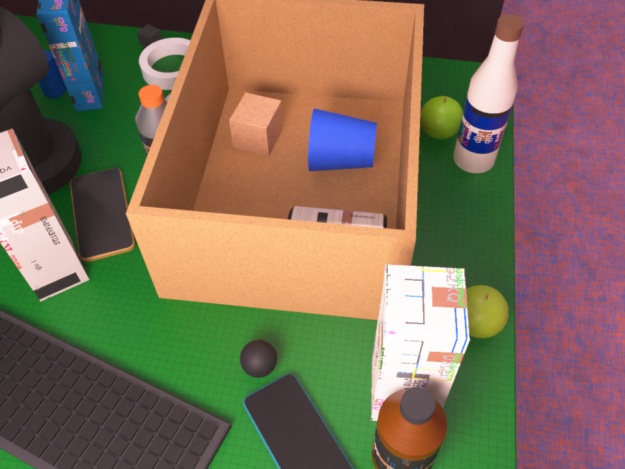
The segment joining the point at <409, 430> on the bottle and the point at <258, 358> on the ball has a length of 20.1cm.
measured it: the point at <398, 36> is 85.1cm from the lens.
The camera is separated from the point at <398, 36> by 85.1cm.
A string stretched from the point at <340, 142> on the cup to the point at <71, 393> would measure 41.9cm.
